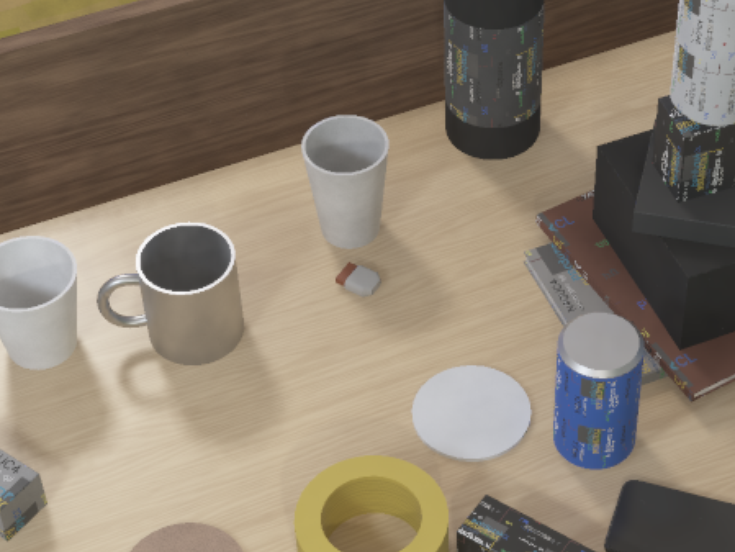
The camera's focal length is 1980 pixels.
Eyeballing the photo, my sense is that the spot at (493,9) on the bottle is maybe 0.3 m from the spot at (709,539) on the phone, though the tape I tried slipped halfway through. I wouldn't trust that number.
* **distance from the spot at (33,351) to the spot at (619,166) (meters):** 0.5
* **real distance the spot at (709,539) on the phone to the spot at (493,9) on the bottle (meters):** 0.5
